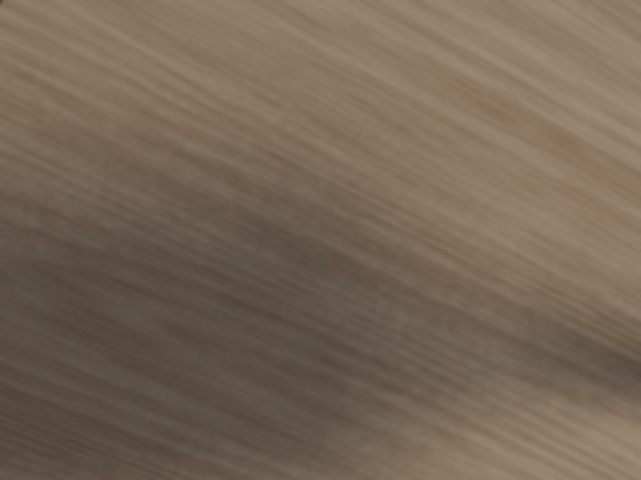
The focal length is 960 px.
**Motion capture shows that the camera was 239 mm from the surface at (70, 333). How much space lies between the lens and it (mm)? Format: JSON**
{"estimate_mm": 239}

